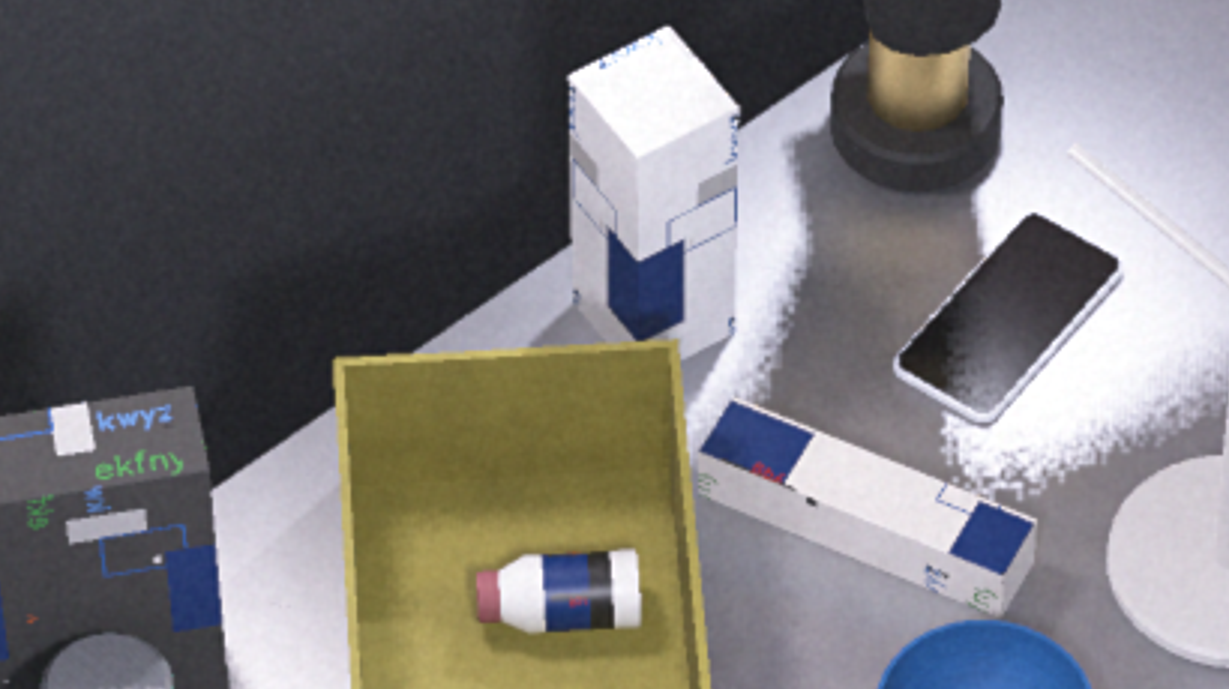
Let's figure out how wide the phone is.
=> 0.07 meters
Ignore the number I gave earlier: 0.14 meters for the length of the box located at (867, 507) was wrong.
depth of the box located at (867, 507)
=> 3.9 meters
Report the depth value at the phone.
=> 4.03 meters
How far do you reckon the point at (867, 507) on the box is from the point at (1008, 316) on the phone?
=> 0.19 meters
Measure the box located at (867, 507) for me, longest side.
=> 0.2 meters
